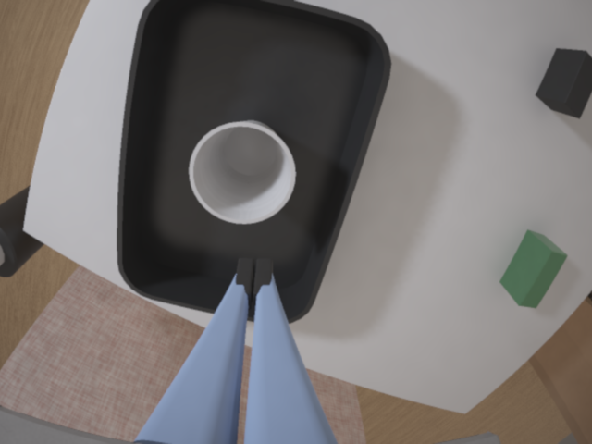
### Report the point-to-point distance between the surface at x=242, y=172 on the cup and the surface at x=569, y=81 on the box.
34.1 cm

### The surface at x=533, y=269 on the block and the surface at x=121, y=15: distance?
51.5 cm

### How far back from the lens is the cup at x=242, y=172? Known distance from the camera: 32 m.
That 32 m doesn't fit this picture. I'd estimate 32.1 cm.

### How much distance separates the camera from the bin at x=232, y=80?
28.7 cm

